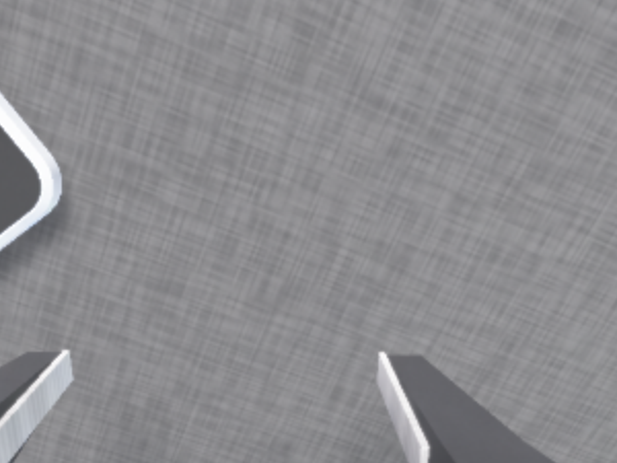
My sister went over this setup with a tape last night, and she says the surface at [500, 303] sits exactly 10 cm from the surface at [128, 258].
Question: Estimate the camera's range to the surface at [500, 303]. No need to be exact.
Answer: approx. 12 cm

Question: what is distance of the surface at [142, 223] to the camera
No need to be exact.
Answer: approx. 11 cm

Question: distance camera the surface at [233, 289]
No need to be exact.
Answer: approx. 12 cm

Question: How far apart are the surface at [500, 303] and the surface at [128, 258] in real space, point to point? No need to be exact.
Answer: 10 cm

